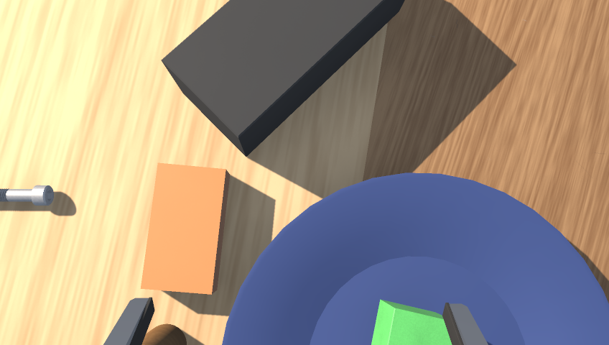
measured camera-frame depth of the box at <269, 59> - 241 millimetres
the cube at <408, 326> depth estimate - 241 millimetres
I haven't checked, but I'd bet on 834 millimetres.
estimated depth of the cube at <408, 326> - 241 millimetres
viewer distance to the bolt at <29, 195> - 269 millimetres
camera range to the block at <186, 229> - 259 millimetres
